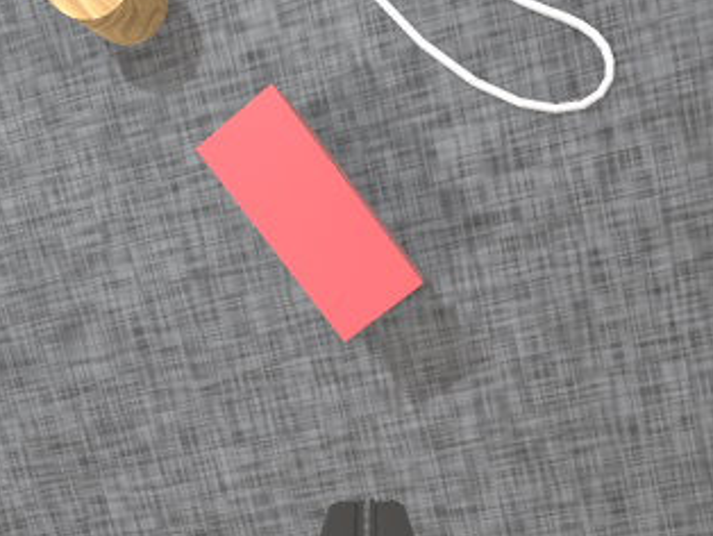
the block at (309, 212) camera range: 25.8 cm
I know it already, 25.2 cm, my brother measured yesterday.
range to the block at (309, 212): 25.2 cm
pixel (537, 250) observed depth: 29.4 cm
